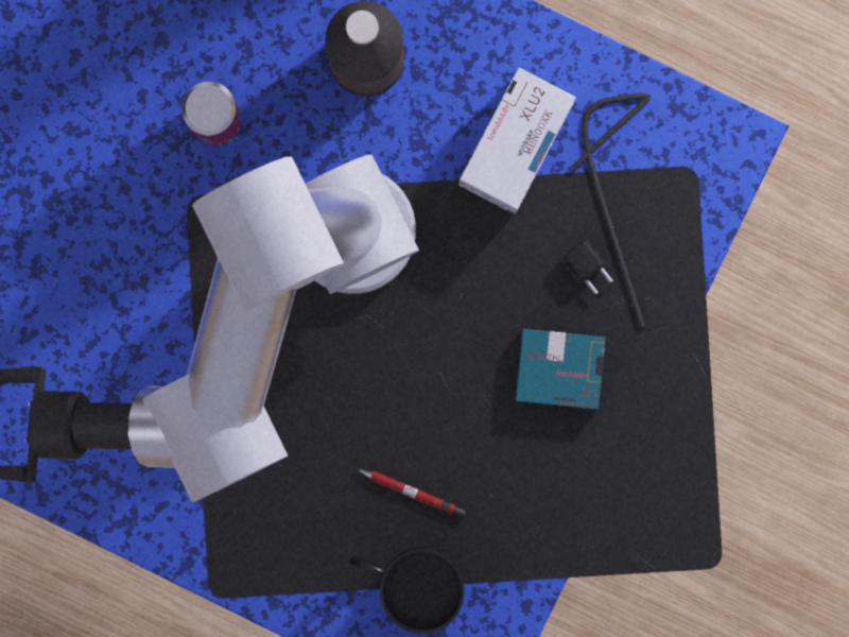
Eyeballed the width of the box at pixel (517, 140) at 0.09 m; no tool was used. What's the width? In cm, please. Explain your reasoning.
Distance from the camera ≈ 380.9 cm
Endpoints: (488, 126), (545, 156)
Size in pixels = sqrt((545 - 488)^2 + (156 - 126)^2) = 64 px
Focal length ≈ 3820 px
True size = distance from the camera * size in pixels / focal length = 380.9 * 64 / 3820 = 6.4 cm
